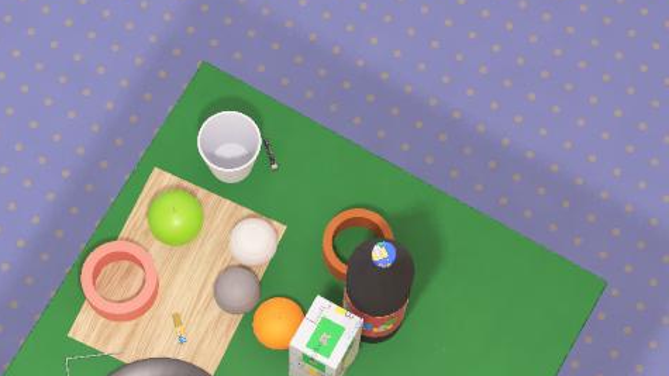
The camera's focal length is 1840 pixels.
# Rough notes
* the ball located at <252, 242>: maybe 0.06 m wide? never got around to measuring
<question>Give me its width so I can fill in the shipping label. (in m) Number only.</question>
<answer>0.07</answer>
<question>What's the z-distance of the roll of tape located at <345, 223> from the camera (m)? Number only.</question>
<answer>2.62</answer>
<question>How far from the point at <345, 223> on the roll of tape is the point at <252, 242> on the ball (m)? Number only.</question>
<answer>0.14</answer>
